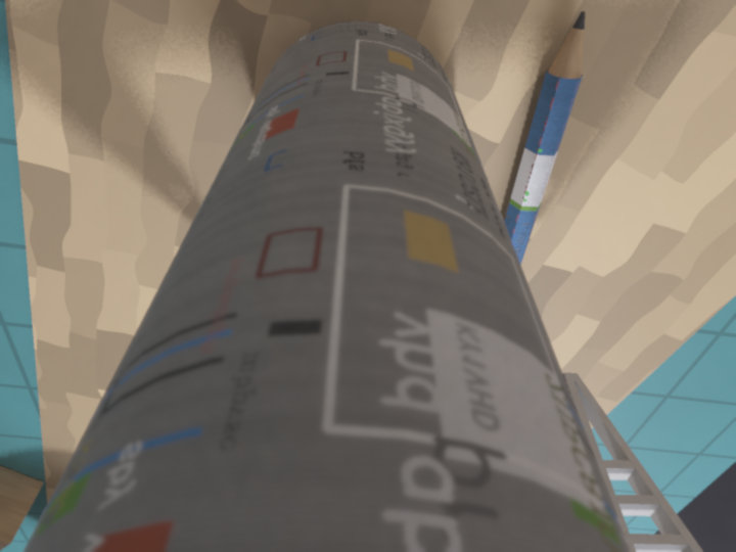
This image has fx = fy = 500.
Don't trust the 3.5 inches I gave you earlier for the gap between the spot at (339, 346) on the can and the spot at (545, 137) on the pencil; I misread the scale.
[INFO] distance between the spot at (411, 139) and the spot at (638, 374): 7.1 inches
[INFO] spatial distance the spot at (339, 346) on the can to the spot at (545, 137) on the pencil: 4.5 inches
